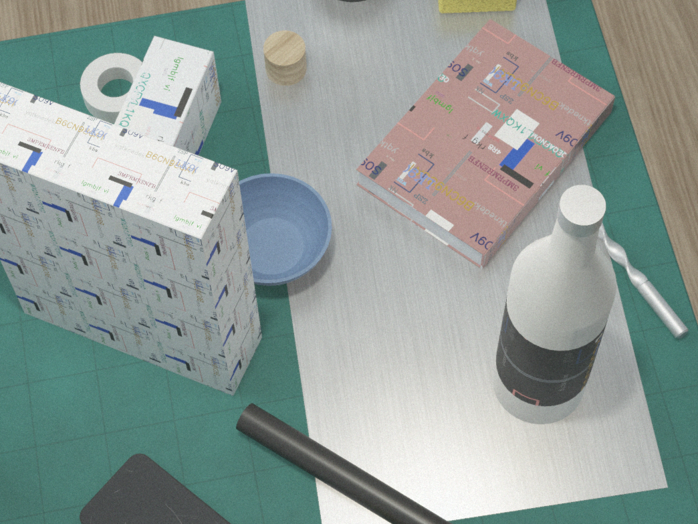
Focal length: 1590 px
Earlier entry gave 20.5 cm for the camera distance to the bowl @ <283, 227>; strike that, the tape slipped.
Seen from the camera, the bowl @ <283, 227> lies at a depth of 136.4 cm.
